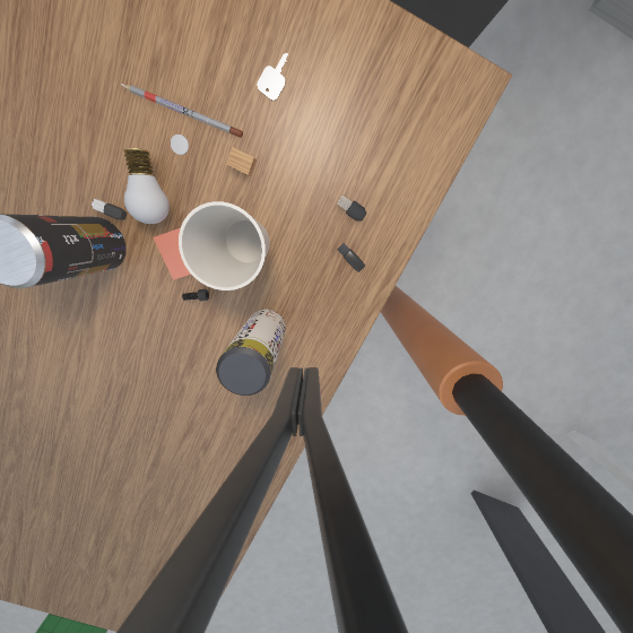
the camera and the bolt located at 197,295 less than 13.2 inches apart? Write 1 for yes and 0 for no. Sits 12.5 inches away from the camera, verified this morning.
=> 1
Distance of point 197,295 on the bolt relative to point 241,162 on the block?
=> About 5.8 inches.
